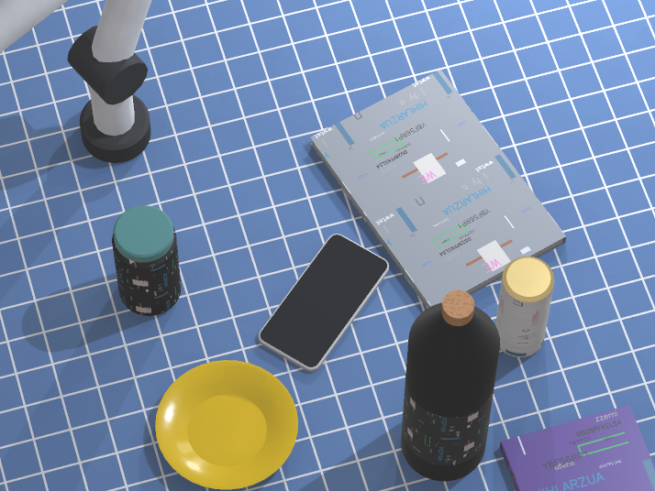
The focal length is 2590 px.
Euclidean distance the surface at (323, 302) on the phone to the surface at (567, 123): 0.35 meters
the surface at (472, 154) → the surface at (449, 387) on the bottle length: 0.44 meters
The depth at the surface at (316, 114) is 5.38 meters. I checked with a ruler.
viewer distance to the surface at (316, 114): 5.38 meters
